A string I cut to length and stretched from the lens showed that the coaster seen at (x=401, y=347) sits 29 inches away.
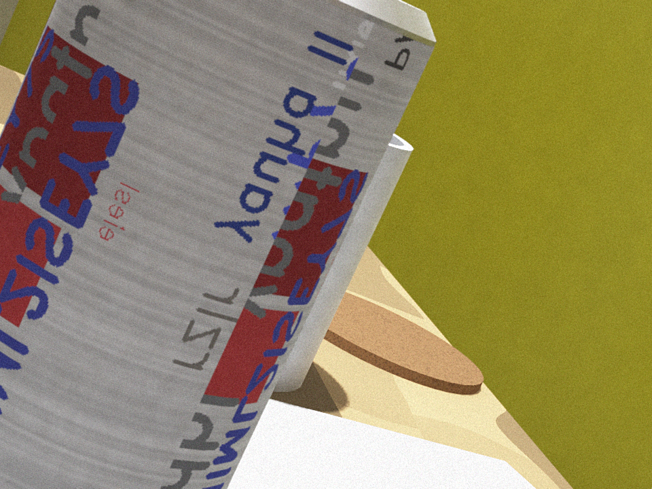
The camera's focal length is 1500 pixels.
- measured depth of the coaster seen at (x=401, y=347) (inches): 29
